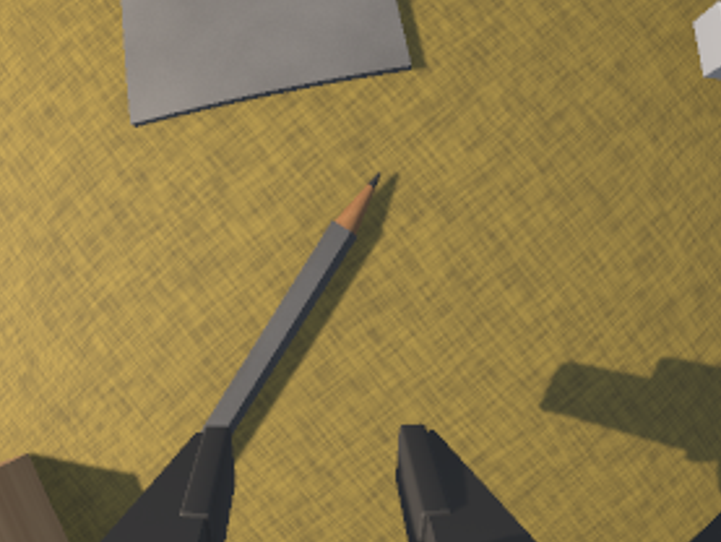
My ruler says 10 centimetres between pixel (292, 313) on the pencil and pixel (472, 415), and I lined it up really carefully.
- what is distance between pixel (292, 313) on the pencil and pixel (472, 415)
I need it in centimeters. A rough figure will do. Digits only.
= 10
